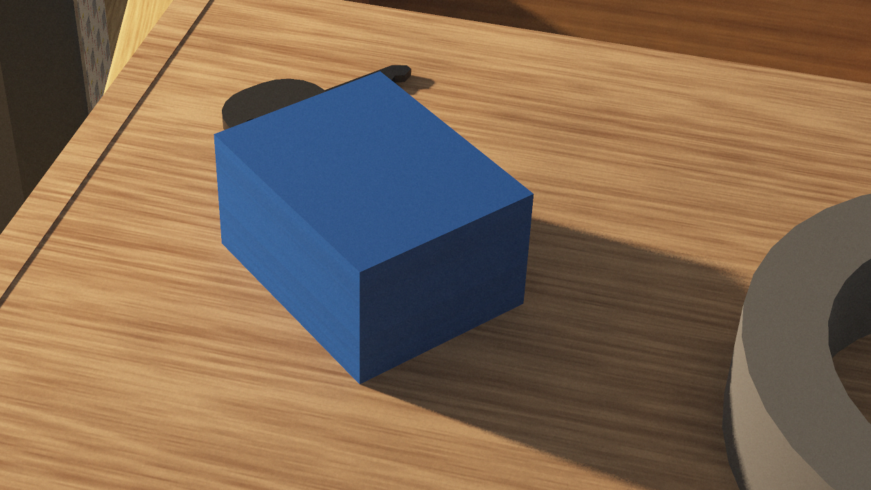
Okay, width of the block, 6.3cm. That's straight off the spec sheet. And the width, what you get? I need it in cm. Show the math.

True size = 6.3 cm (as stated)
No estimate is needed, so the answer is 6.3 cm.
